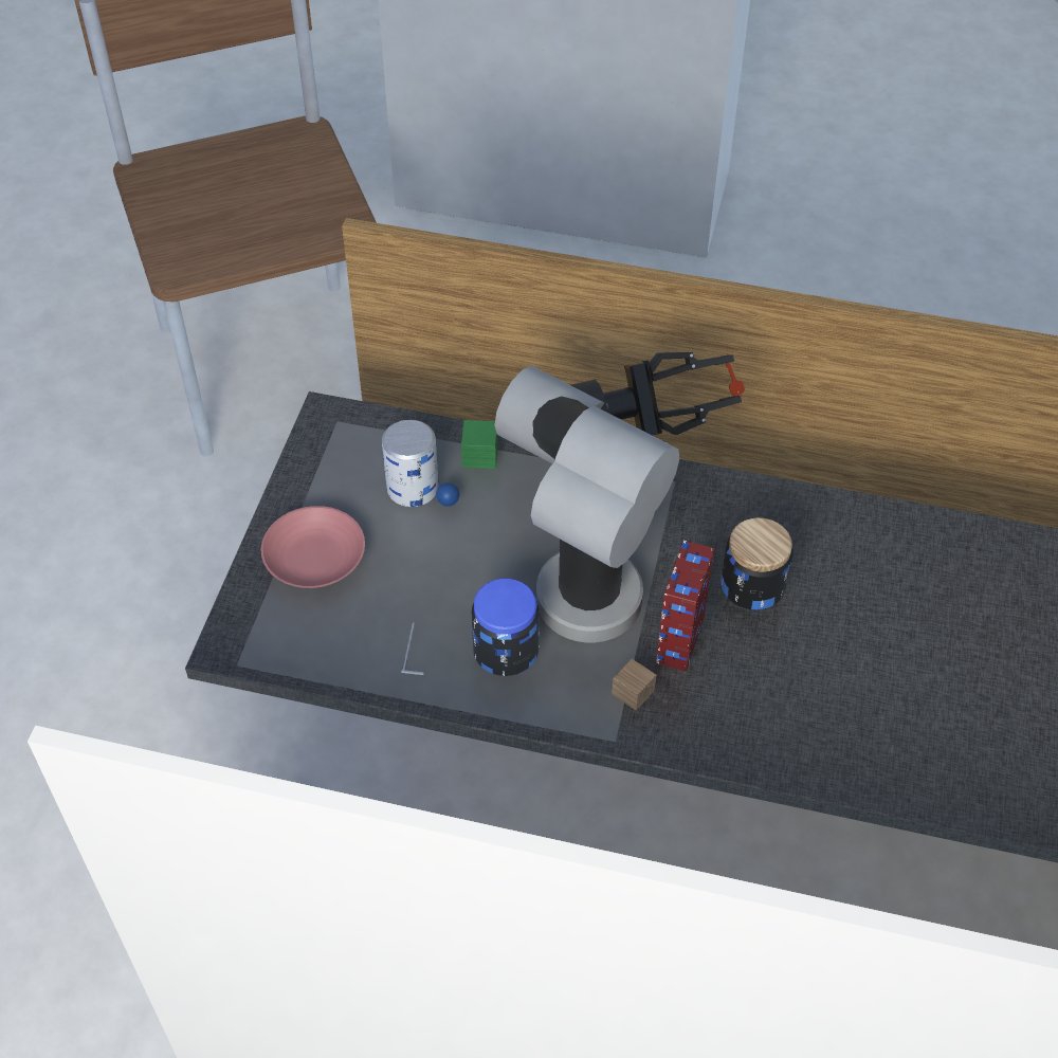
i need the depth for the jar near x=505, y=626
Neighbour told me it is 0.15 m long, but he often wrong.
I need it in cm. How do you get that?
Physical size ≈ 12.8 cm
Edges: (505, 579), (505, 675)
Size in pixels = 675 − 579 = 96 px
Focal length ≈ 1600 px
Distance = focal length × physical size / size in pixels = 1600 × 12.8 / 96 = 213.3 cm
